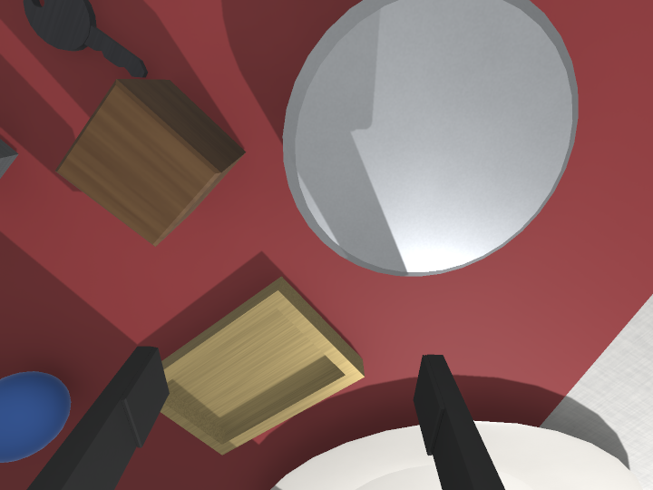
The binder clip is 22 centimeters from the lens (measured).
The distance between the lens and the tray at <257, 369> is 18 centimeters.
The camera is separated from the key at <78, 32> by 11 centimeters.
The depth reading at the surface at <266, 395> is 18 centimeters.
